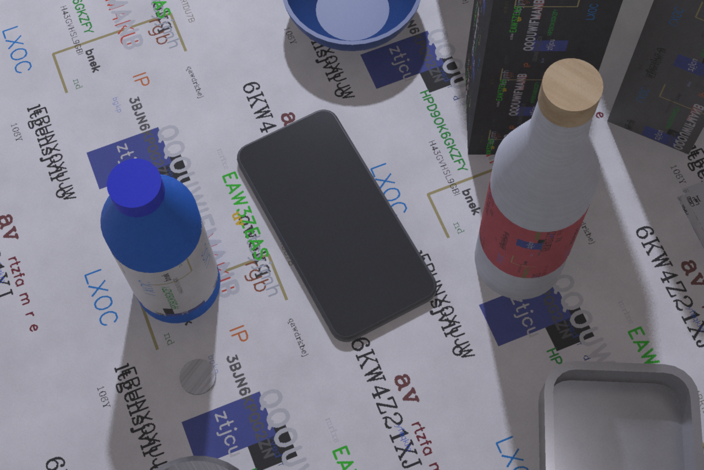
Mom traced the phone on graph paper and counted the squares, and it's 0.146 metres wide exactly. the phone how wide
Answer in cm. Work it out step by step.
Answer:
Actual span = 14.6 cm (your figure)
No estimate is needed, so the answer is 14.6 cm.
